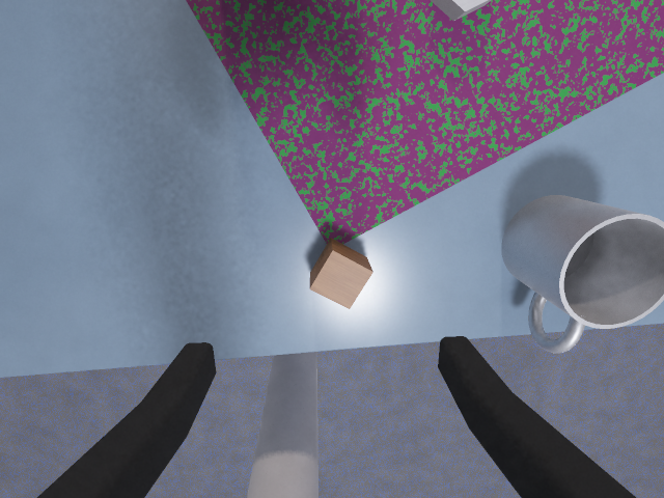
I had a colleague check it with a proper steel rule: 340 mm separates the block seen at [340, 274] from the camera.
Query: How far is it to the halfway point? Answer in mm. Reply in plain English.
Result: Going by the figure you gave, it's 170 mm.
